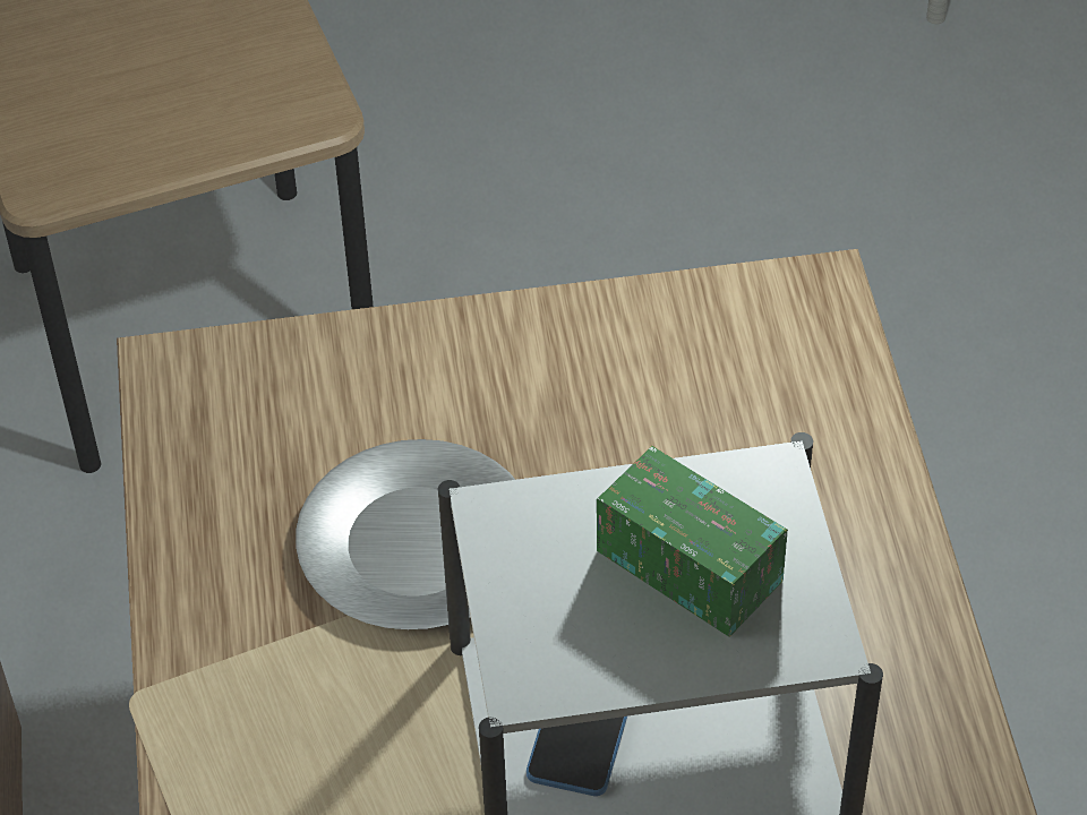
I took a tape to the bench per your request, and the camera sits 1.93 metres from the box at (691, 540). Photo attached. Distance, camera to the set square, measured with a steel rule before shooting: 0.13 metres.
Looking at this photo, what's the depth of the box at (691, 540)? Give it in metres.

1.93

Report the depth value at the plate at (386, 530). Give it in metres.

2.31

